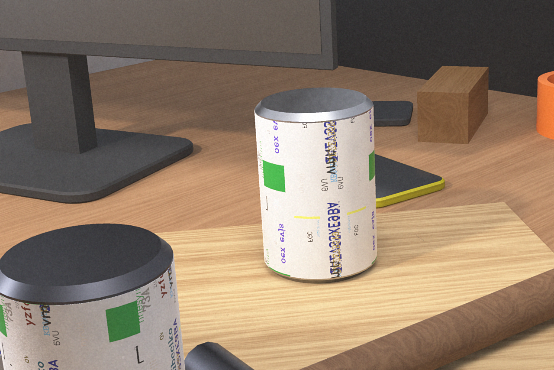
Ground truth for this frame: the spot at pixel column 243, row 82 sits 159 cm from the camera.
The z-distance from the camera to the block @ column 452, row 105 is 117.4 cm.
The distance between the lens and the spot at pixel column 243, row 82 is 159 cm.
